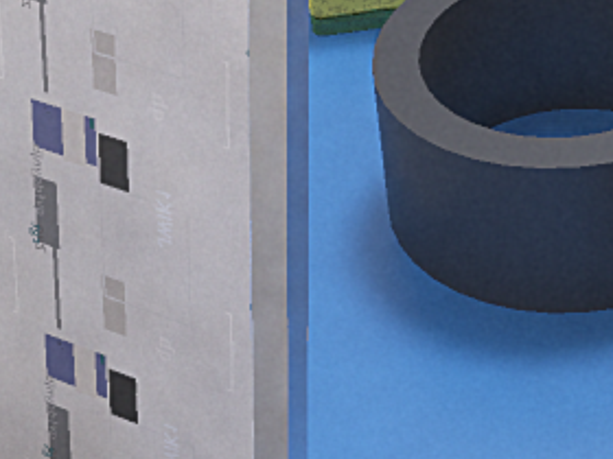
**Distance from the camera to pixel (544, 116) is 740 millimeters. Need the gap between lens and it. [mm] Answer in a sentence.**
Relative to the camera, pixel (544, 116) sits at a depth of 740 mm.

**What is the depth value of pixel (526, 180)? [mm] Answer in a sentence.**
The distance from the camera to pixel (526, 180) is 649 mm.

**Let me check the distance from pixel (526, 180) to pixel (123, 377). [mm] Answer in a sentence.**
The straight-line distance between pixel (526, 180) and pixel (123, 377) is 124 mm.

